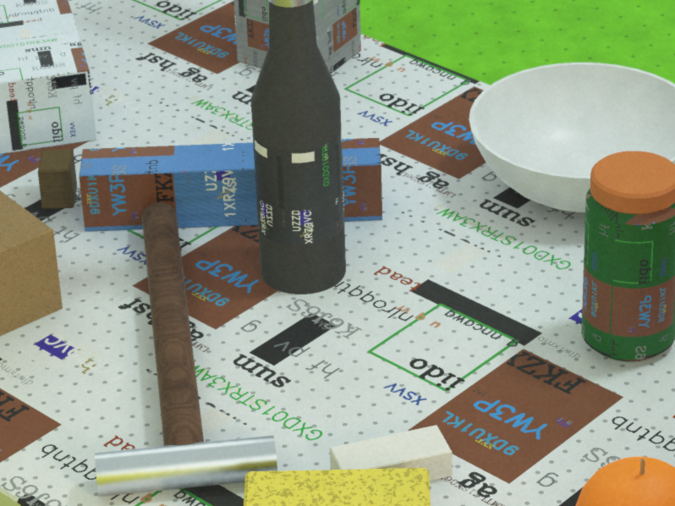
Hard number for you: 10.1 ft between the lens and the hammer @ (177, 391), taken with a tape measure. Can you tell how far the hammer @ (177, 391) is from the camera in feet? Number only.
10.1
